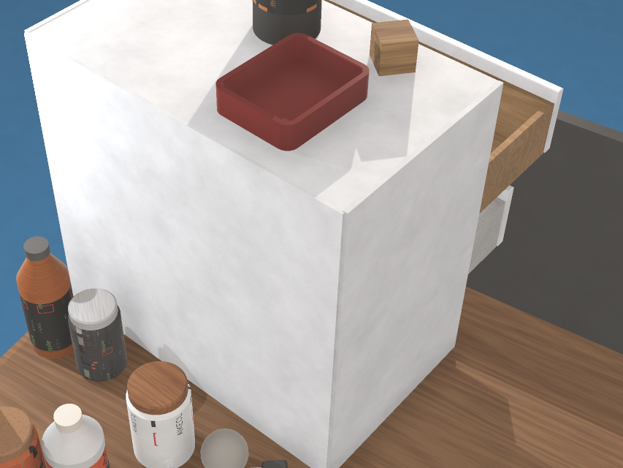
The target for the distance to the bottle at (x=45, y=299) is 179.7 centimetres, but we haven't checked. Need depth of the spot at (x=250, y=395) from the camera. Roughly 129.5 centimetres.
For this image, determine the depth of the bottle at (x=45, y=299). Roughly 132.5 centimetres.
